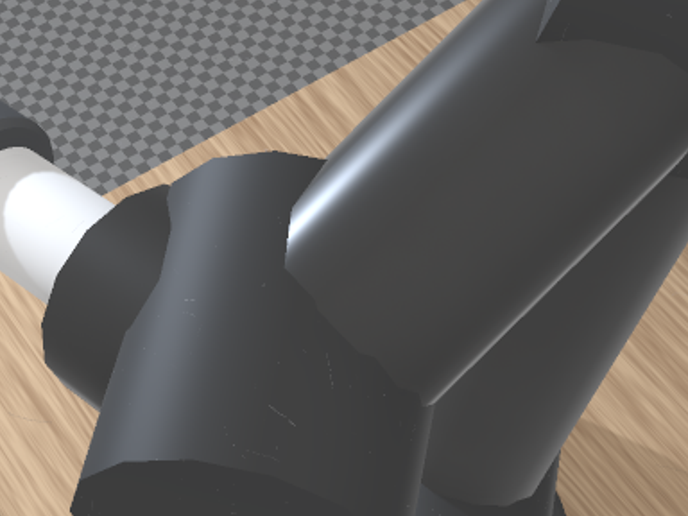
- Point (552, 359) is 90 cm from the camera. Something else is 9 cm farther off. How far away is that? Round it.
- 99 cm
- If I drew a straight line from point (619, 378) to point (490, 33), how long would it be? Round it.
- 66 cm
